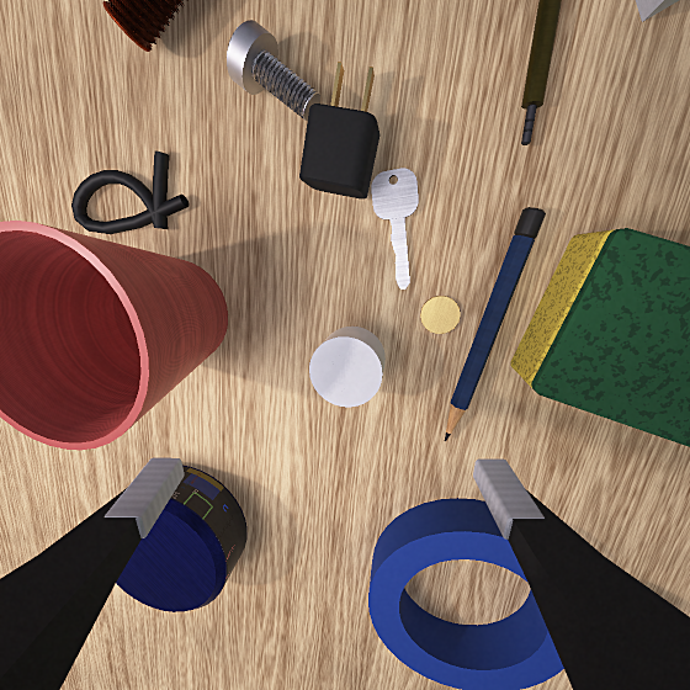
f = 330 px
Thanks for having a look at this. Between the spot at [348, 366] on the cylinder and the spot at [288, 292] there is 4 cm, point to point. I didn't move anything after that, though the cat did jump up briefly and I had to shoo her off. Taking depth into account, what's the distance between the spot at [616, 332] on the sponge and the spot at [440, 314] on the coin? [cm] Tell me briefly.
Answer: 5.1 cm
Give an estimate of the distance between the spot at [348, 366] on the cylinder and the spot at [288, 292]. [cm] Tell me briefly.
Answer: 4 cm
